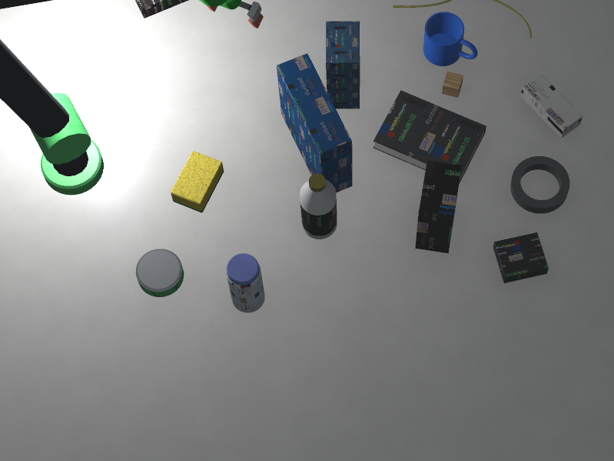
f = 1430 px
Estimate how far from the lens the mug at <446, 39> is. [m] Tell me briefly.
It's roughly 2.83 m from the lens.

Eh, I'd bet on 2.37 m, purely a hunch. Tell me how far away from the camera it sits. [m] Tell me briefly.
2.83 m from the camera.

